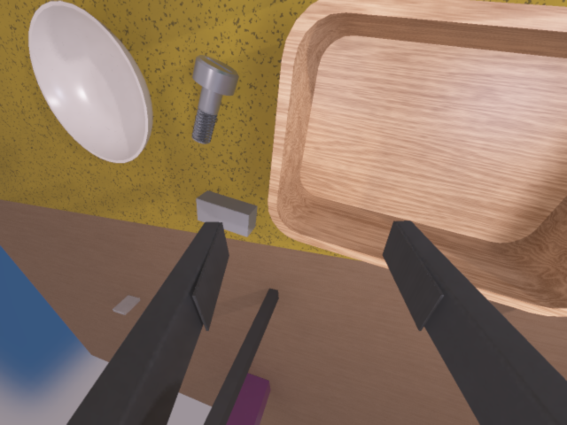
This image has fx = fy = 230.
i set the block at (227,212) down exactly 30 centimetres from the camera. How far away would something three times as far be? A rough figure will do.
90 centimetres.
